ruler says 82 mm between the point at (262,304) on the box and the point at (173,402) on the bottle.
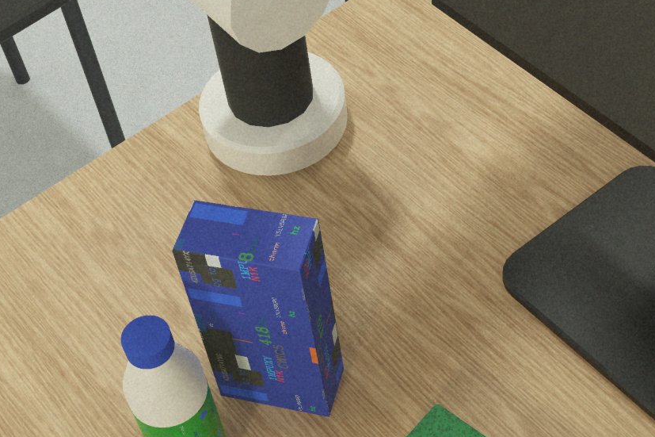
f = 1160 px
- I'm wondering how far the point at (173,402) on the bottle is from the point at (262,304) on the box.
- 82 mm
